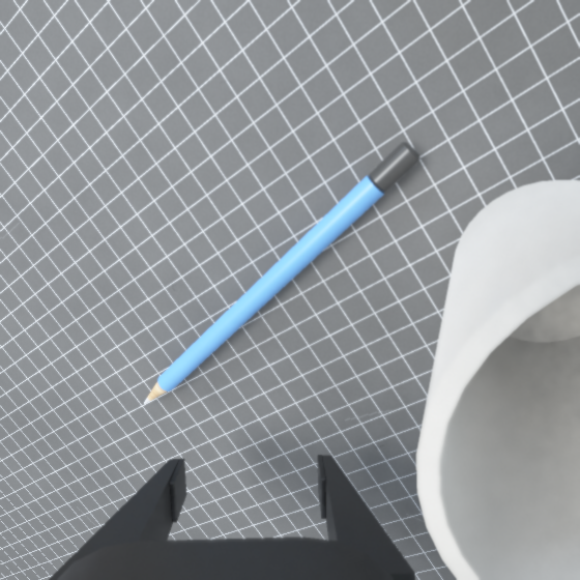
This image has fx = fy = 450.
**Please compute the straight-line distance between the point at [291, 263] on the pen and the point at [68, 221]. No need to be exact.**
Estimated: 0.09 meters.

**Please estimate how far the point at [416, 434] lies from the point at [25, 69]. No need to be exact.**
0.19 meters or so.

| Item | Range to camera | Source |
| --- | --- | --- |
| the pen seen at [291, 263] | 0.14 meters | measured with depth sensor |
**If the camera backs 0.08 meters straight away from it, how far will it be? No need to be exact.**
That would be 0.22 meters.

